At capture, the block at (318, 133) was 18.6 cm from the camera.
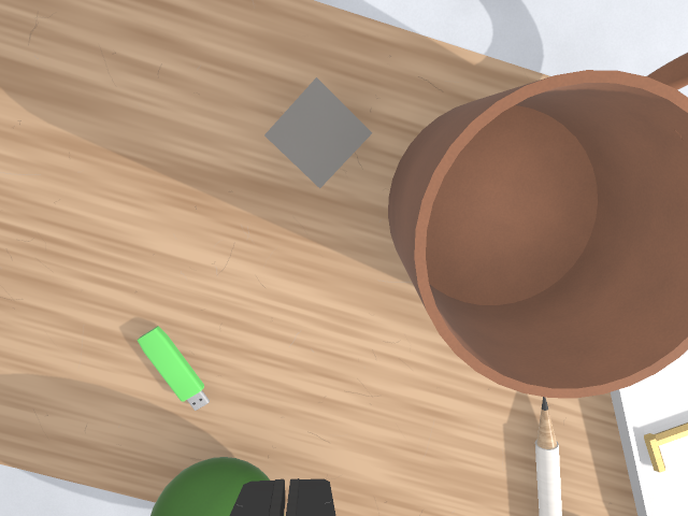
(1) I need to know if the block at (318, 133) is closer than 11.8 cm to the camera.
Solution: no
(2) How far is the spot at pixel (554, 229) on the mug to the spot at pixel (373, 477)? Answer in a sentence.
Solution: It comes to 14.4 cm.
